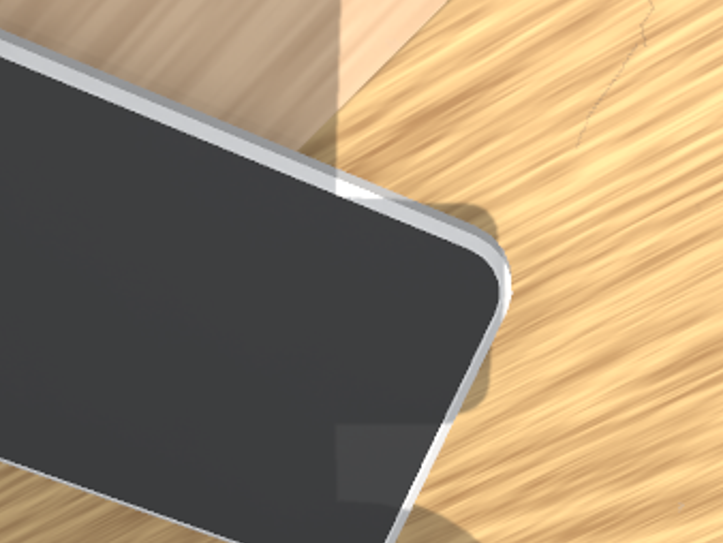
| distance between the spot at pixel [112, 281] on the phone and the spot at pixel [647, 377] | 9.2cm |
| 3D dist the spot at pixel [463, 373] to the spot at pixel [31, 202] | 7.3cm |
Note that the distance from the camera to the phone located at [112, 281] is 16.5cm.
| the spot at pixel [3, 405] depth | 17.5cm |
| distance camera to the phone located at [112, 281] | 16.5cm |
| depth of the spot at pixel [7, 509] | 19.6cm |
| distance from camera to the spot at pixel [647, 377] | 17.2cm |
